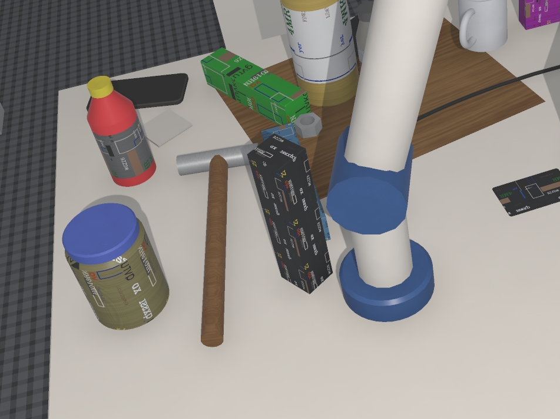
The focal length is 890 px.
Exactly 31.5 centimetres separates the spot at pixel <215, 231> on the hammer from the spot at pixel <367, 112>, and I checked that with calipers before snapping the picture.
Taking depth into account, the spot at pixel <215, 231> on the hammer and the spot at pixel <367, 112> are 31.5 centimetres apart.
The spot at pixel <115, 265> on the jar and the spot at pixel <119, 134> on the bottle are 23.6 centimetres apart.
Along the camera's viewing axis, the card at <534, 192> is 96.6 centimetres out.
